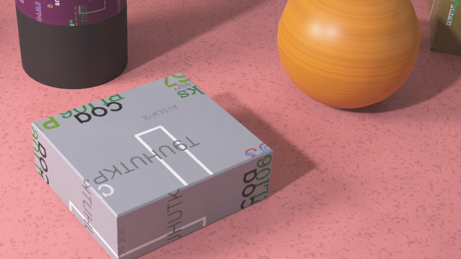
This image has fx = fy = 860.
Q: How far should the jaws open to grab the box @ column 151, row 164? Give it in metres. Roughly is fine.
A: 0.09
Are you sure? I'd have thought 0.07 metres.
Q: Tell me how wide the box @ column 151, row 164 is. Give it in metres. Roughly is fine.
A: 0.09
